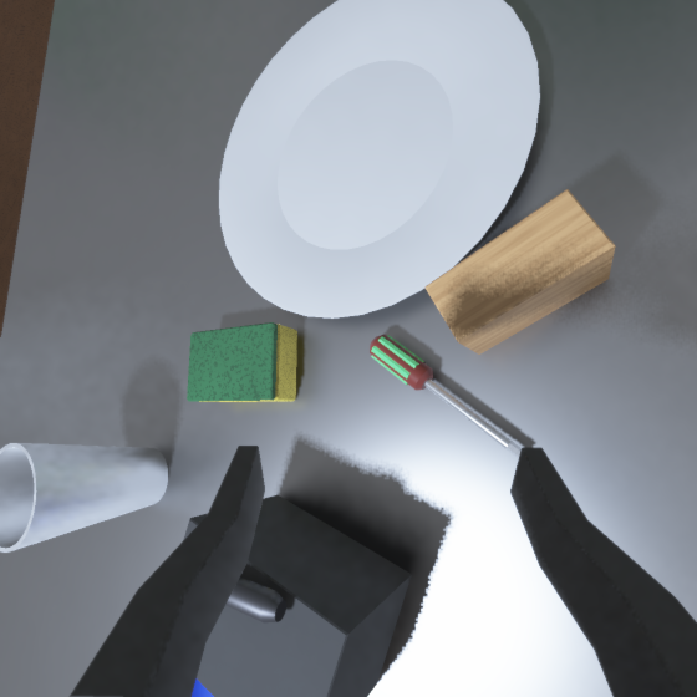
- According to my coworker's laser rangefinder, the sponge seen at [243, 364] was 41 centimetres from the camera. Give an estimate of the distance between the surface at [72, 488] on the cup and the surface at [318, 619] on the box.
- Measured in 3D, the distance from the surface at [72, 488] on the cup to the surface at [318, 619] on the box is 27.7 centimetres.
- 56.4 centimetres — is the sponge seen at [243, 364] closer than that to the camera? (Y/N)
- Y
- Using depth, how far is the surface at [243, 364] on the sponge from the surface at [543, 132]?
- The distance from the surface at [243, 364] on the sponge to the surface at [543, 132] is 33.1 centimetres.
